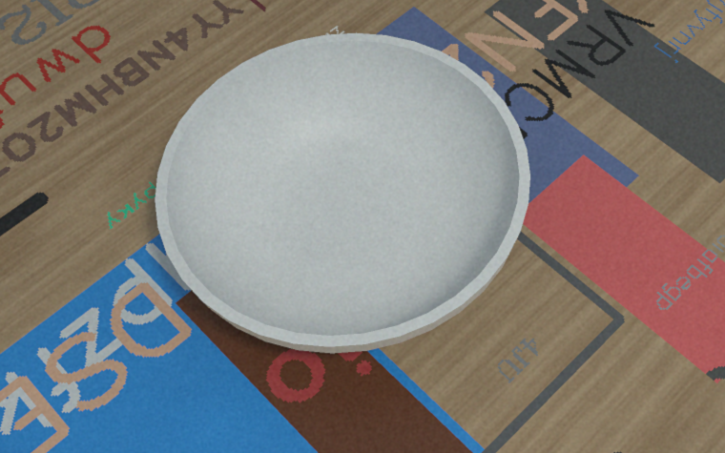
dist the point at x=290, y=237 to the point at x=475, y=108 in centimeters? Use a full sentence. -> Going straight from the point at x=290, y=237 to the point at x=475, y=108 covers 6.7 cm.
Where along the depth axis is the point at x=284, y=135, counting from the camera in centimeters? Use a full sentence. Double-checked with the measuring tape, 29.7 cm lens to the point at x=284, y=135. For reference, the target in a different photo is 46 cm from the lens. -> The distance between the lens and the point at x=284, y=135 is 29.7 cm.
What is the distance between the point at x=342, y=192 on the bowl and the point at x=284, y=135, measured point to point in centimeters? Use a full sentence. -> The direct distance between the point at x=342, y=192 on the bowl and the point at x=284, y=135 works out to 2.5 cm.
